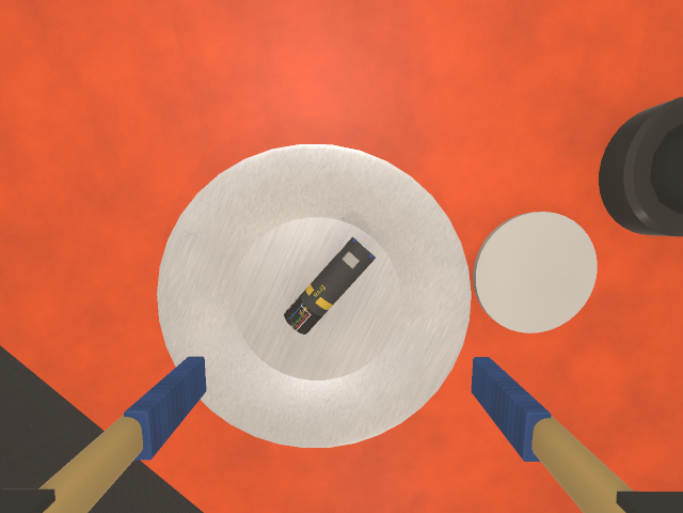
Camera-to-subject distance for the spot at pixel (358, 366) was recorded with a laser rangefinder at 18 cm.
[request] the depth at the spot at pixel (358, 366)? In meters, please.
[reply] 0.18 m
